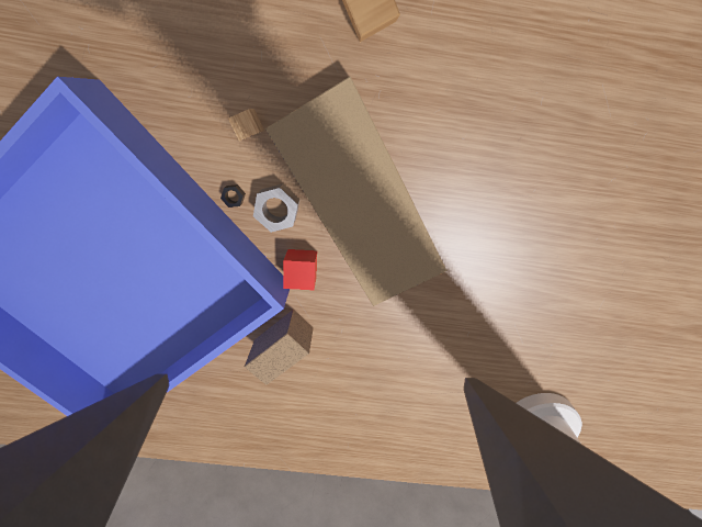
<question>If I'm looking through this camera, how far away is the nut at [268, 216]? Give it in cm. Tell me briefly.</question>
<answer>Estimated at 36.7 centimeters.</answer>
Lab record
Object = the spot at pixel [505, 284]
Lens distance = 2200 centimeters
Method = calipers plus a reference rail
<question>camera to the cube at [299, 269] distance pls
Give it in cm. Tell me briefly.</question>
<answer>Its depth is about 37 centimeters.</answer>
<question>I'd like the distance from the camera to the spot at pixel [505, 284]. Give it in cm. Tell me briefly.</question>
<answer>Roughly 41.2 centimeters. The 2200 centimeters figure must have the wrong number or unit.</answer>
